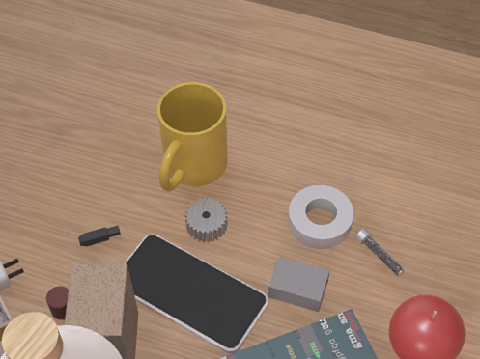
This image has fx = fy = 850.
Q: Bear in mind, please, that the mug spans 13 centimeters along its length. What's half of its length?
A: 6.5 centimeters.
